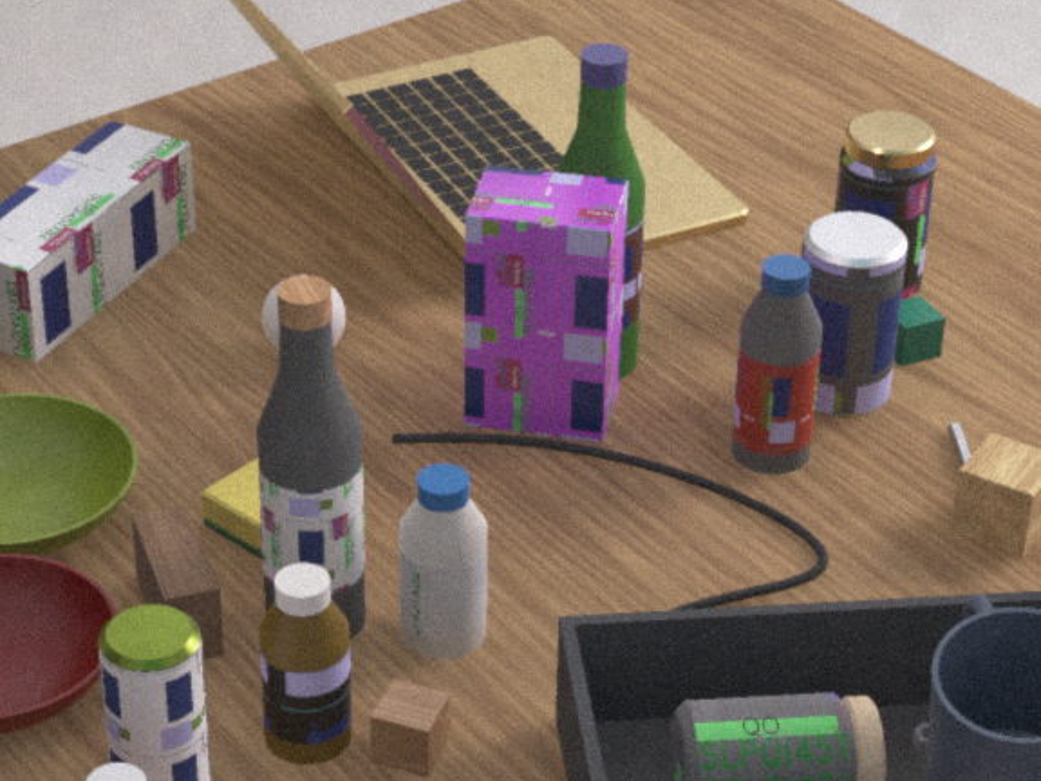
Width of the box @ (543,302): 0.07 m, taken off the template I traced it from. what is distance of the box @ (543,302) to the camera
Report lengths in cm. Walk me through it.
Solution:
Physical size = 7.0 cm, as given
Edges: (465, 300), (620, 307)
Size in pixels = √((620 − 465)² + (307 − 300)²) = 155 px
Focal length ≈ 2720 px
Distance from the camera = focal length × physical size / size in pixels = 2720 × 7.0 / 155 = 122.8 cm
